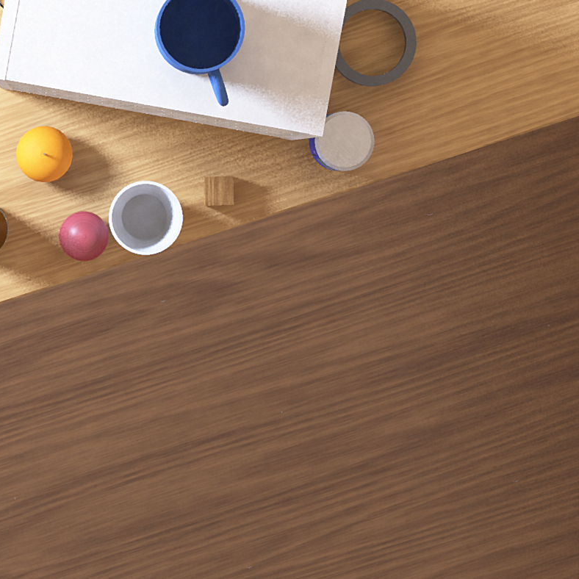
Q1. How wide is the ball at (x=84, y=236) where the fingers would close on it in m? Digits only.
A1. 0.06

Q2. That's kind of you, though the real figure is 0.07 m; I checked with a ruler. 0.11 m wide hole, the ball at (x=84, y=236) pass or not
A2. yep

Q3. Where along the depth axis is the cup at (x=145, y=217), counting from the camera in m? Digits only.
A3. 6.05

